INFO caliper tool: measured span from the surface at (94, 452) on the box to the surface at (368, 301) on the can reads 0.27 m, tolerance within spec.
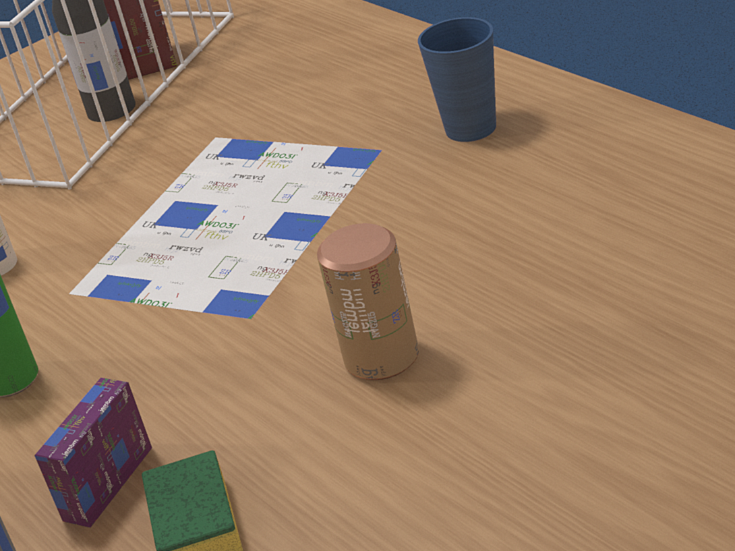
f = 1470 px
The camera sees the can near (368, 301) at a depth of 1.29 m.
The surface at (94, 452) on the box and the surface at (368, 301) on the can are 0.27 m apart.
